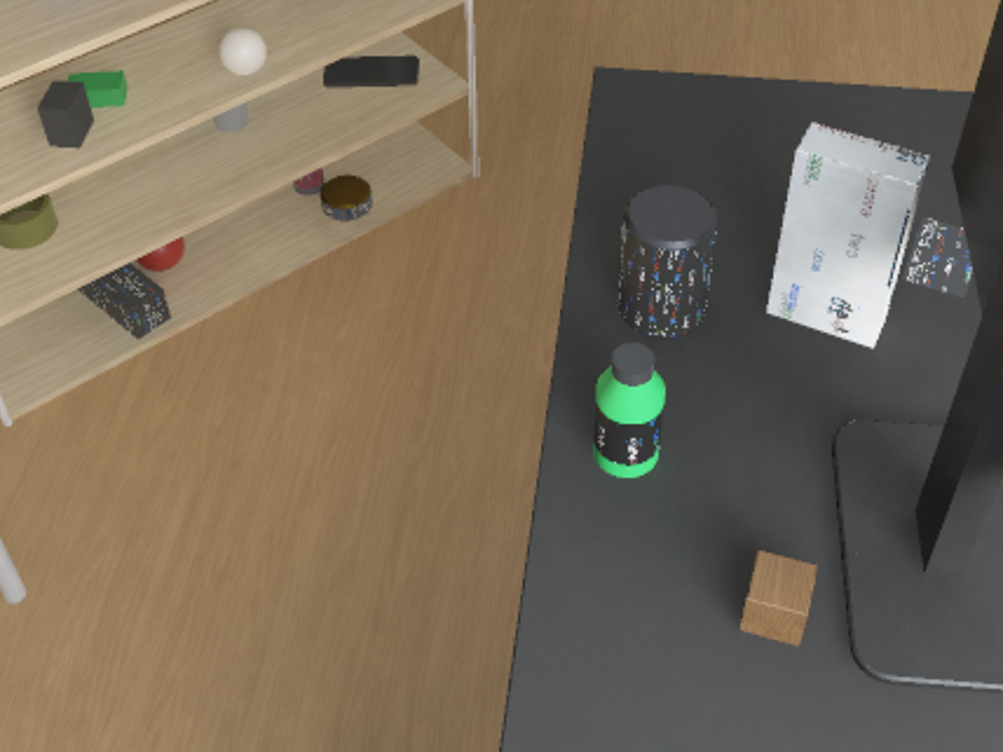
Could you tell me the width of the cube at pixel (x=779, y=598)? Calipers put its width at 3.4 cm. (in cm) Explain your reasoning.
Real size ≈ 3.4 cm (your figure)
Answer: 3.4 cm
